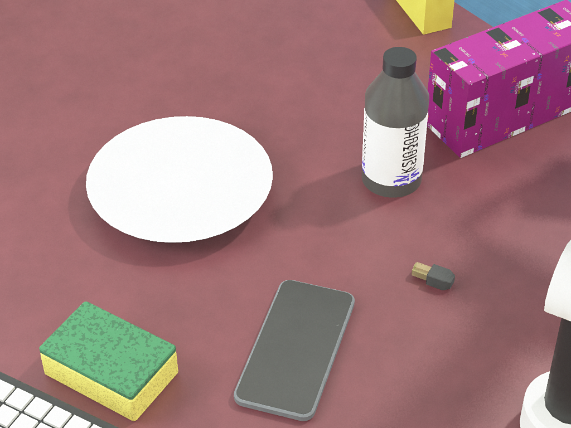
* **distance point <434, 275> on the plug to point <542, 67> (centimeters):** 25.5
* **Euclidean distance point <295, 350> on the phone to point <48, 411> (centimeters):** 21.1
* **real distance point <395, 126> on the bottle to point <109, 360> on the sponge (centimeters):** 33.8
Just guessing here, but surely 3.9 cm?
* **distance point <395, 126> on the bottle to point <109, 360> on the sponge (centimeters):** 33.8
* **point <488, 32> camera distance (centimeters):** 126.1
